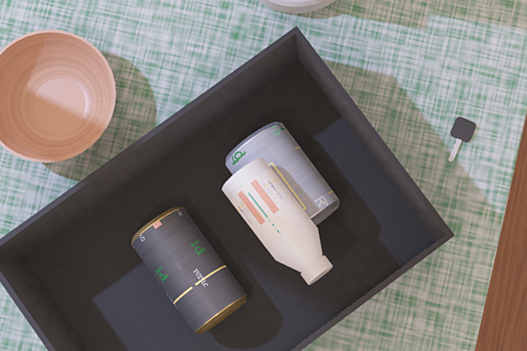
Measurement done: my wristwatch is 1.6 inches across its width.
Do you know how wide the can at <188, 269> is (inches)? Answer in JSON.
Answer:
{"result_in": 2.5}
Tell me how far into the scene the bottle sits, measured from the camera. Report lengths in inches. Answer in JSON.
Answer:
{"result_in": 41.6}
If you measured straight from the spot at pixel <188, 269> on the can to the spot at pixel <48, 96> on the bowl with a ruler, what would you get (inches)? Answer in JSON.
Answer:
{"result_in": 10.3}
